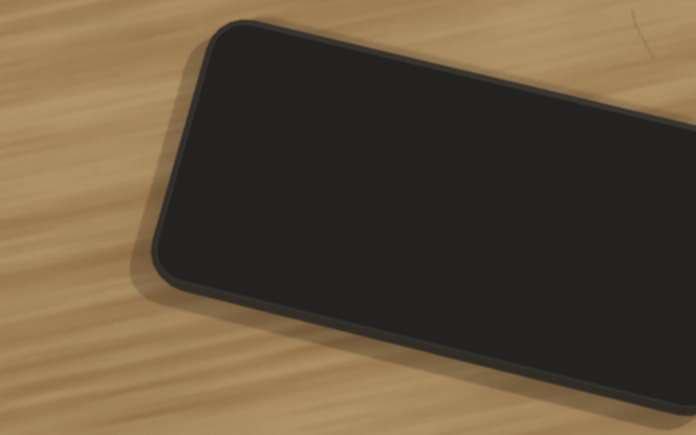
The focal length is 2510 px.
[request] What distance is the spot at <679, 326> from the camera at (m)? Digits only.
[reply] 0.654
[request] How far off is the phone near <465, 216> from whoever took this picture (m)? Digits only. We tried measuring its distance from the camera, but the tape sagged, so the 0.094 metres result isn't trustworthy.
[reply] 0.664
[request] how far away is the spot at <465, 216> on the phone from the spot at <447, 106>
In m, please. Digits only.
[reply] 0.03
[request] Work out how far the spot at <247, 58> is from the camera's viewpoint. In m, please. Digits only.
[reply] 0.678
